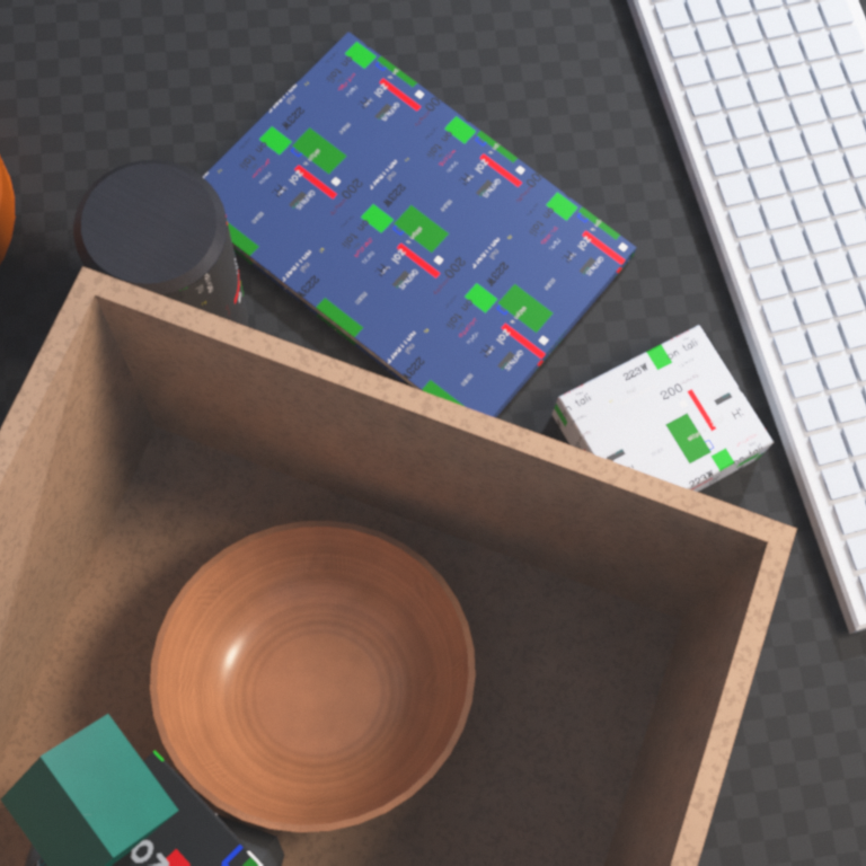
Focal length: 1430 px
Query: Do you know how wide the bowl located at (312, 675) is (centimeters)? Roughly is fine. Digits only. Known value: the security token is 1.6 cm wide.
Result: 14
